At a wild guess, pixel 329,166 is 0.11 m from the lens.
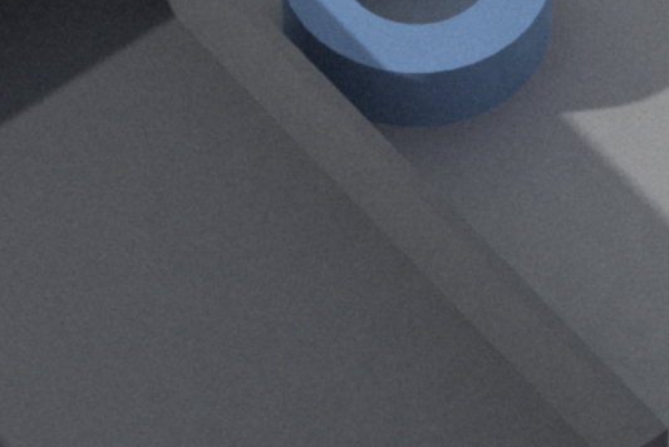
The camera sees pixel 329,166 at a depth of 1.26 m.
